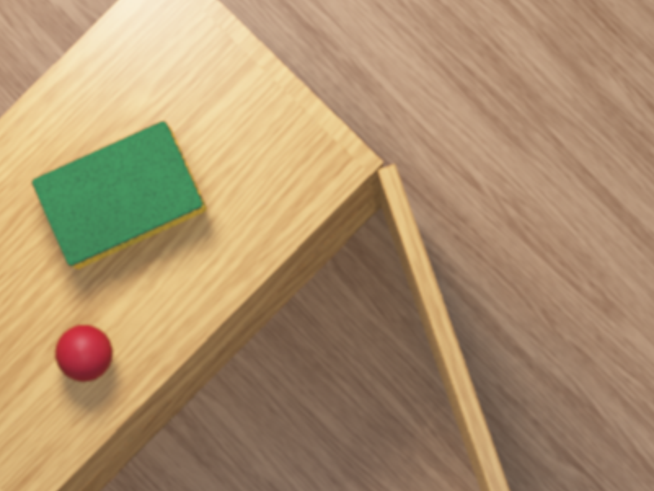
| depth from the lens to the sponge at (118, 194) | 5.6 ft |
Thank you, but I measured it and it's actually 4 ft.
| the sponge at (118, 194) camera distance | 4 ft |
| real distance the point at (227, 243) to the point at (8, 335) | 0.4 ft |
